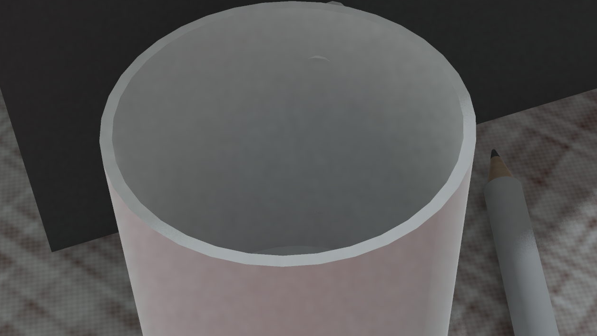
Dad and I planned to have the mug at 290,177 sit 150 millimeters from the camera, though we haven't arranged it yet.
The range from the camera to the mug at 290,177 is 334 millimeters.
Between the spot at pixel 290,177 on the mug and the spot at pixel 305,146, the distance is 15 millimeters.
